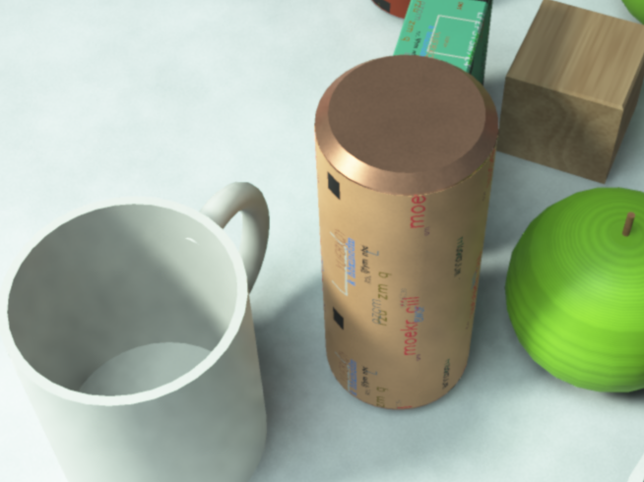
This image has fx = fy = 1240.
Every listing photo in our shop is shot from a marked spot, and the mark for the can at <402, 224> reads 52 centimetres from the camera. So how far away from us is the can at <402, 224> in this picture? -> 52 centimetres
